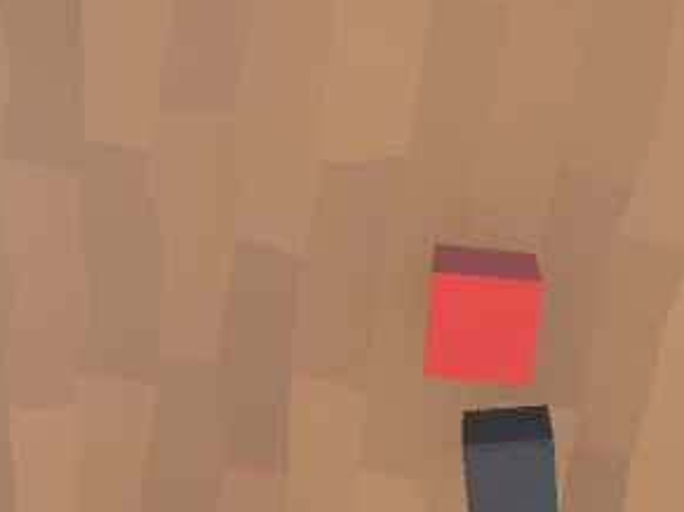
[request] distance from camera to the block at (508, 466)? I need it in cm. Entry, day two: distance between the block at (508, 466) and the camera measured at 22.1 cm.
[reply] 22.1 cm.
